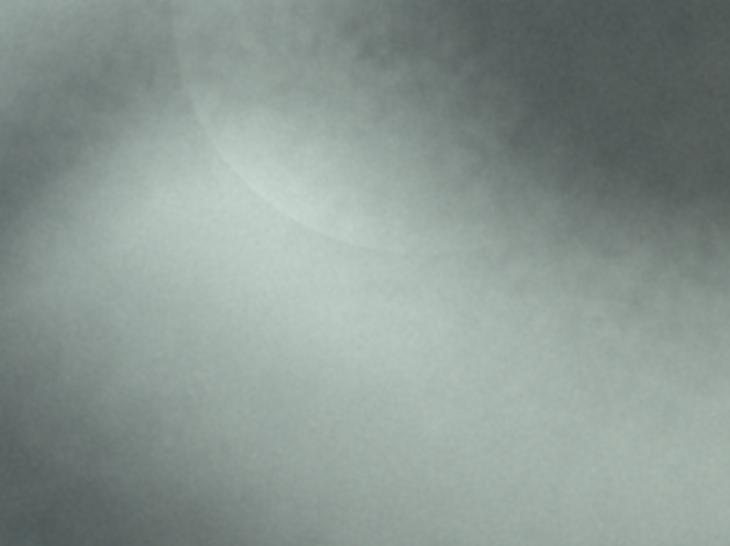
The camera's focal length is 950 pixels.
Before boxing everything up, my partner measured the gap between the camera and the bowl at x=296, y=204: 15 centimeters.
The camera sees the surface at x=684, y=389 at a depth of 15.2 centimeters.
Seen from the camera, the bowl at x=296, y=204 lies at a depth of 15 centimeters.
